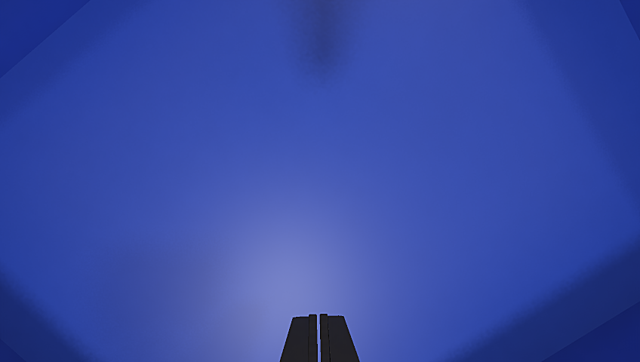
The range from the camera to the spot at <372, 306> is 21 cm.
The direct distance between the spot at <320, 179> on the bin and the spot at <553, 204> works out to 10 cm.
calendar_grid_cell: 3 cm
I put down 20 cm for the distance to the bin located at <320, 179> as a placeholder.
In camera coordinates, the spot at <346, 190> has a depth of 19 cm.
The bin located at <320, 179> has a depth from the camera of 19 cm.
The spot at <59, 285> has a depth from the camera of 20 cm.
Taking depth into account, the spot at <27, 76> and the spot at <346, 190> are 13 cm apart.
